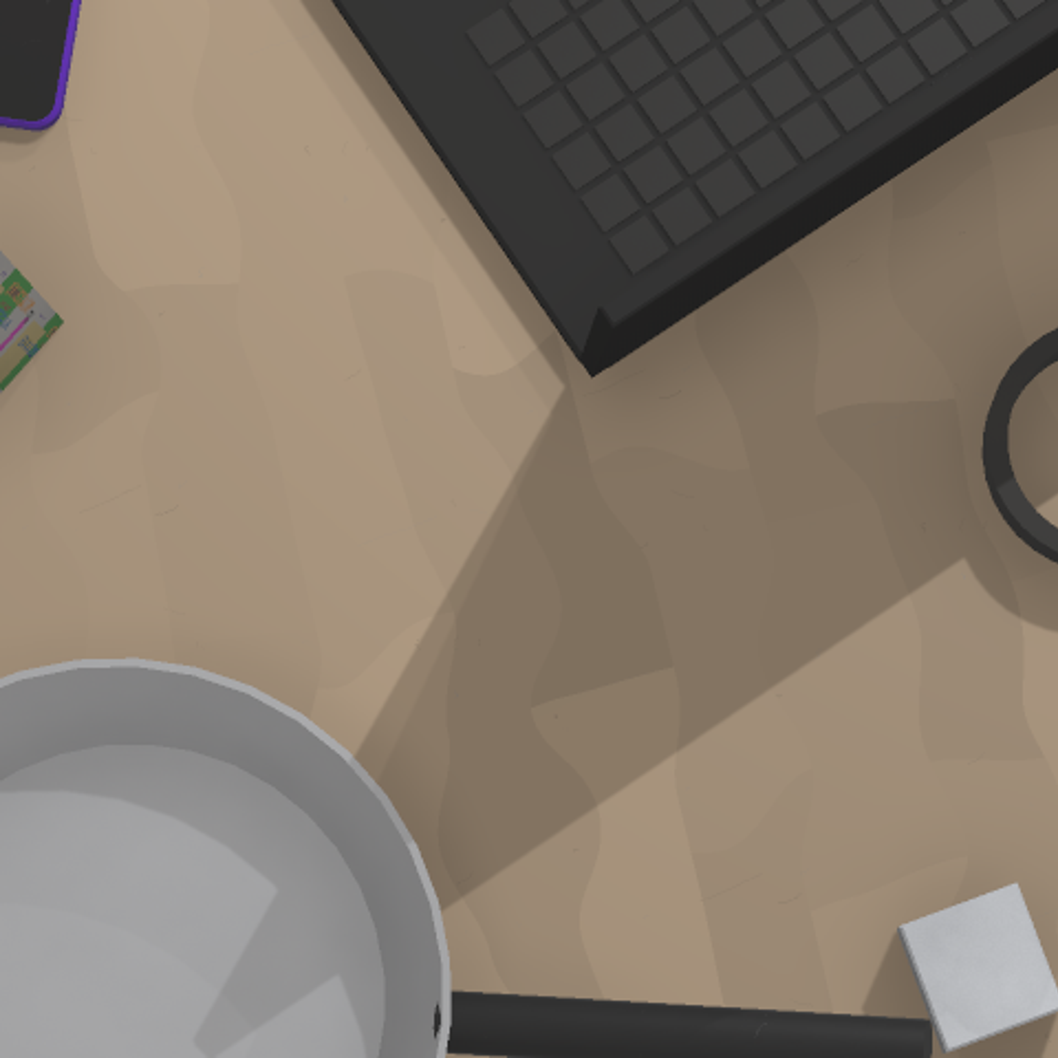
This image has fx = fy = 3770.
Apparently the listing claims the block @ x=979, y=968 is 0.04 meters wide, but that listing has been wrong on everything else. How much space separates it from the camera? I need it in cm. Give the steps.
True span ≈ 4.5 cm
Opposite edges: (919, 990), (1039, 946)
Span in pixels = √((1039 - 919)² + (990 - 946)²) = 128 px
Depth = focal length · true span / span in pixels = 3770 · 4.5 / 128 = 132.5 cm
